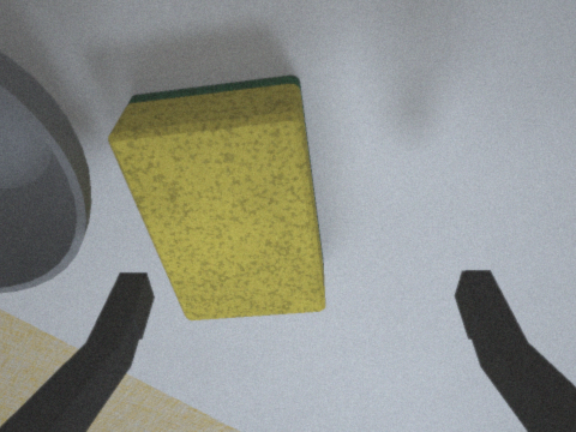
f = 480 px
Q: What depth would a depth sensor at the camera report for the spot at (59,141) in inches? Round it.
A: Around 6 inches.
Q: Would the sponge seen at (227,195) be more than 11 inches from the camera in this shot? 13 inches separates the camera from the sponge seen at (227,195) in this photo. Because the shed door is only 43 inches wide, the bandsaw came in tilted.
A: Yes.
